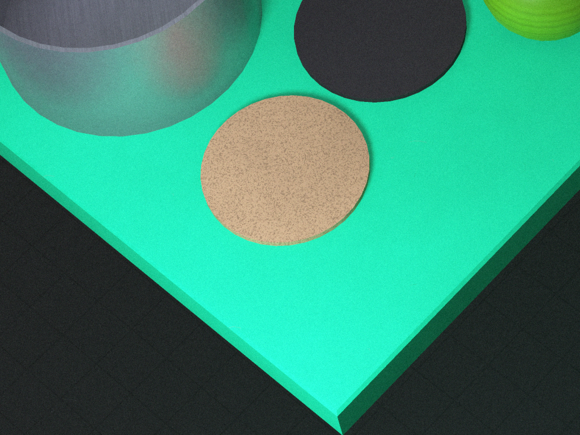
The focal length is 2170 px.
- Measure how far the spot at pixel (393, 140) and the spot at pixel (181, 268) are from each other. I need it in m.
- 0.15 m
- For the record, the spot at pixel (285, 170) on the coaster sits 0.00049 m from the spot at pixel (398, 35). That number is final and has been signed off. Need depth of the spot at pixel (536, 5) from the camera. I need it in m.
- 1.24 m
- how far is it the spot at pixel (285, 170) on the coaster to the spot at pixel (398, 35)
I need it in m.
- I think there's been a mix-up: it looks like 0.11 m, not 0.00049 m.
